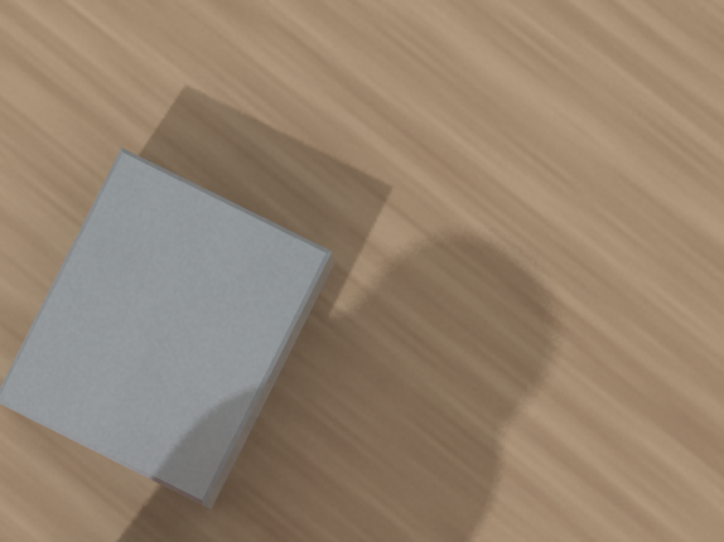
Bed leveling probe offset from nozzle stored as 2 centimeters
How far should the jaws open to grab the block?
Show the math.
Depth ≈ 54.8 cm
Opposite edges: (58, 273), (274, 382)
Apparent size = √((274 - 58)² + (382 - 273)²) = 242 px
Focal length ≈ 3220 px
Physical size = depth × apparent size / focal length = 54.8 × 242 / 3220 = 4.1 cm
